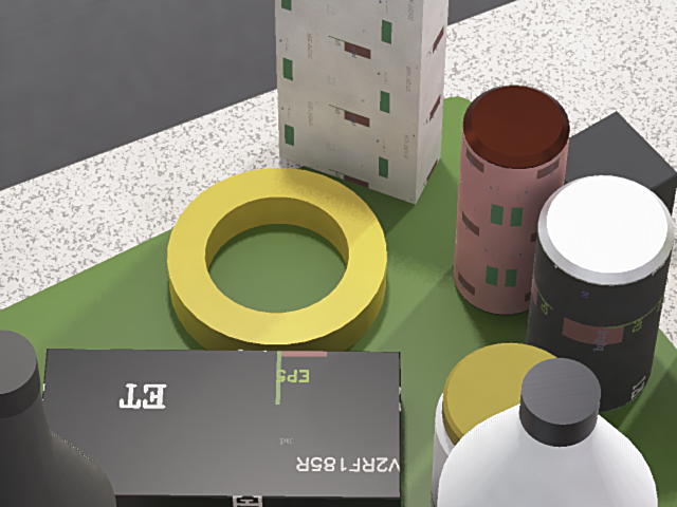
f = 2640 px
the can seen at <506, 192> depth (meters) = 1.31
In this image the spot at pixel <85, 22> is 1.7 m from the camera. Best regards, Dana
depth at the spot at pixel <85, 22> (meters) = 1.7
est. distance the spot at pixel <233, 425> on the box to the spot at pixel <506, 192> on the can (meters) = 0.16
